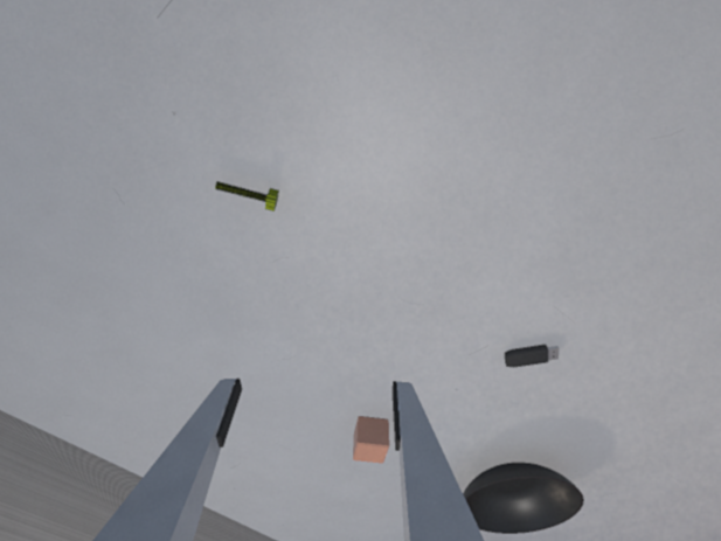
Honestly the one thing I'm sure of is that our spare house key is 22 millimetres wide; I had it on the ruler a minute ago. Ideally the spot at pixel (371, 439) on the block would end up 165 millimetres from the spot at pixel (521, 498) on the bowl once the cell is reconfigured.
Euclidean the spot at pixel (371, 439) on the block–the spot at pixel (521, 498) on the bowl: 240 millimetres
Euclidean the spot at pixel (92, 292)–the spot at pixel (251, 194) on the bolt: 171 millimetres
